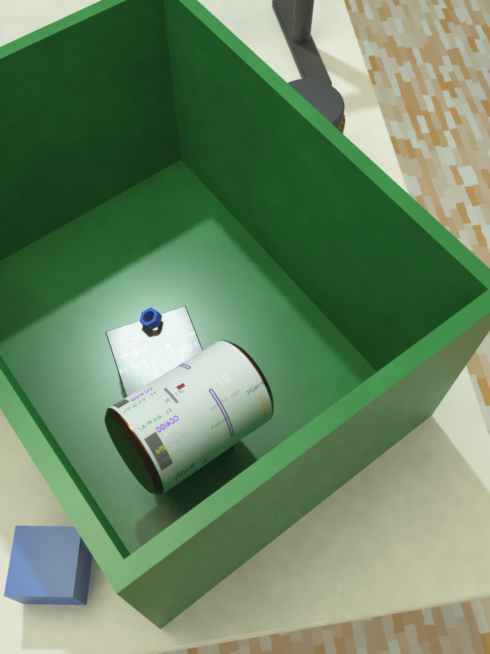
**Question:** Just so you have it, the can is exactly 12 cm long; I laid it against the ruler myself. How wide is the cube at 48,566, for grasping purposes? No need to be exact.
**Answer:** 6 cm

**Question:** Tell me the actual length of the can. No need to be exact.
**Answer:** 12 cm

